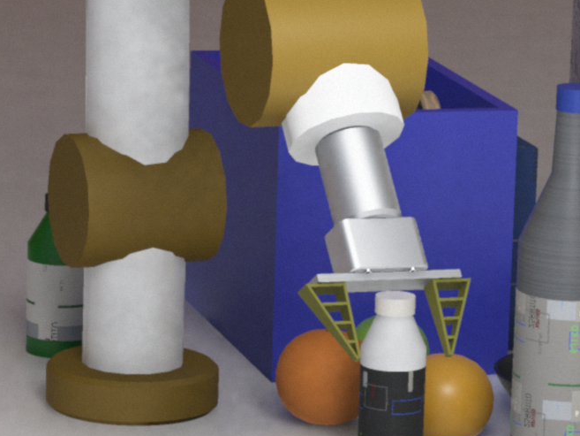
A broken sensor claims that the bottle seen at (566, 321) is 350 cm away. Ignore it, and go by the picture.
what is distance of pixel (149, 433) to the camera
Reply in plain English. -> The range from the camera to pixel (149, 433) is 322 cm.
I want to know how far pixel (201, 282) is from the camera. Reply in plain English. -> Pixel (201, 282) sits 361 cm from the camera.
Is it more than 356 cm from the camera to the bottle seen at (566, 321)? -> No
